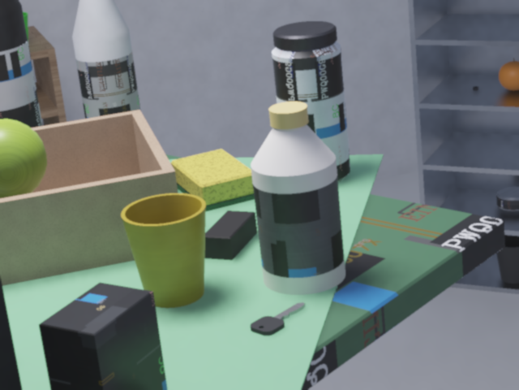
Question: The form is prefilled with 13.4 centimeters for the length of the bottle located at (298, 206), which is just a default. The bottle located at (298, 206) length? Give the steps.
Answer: Distance ≈ 98.8 cm
Edges: (286, 102), (307, 293)
Size in the image = √((307 - 286)² + (293 - 102)²) = 192 px
Focal length ≈ 1250 px
Physical size = distance · size in the image / focal length = 98.8 · 192 / 1250 = 15.2 cm
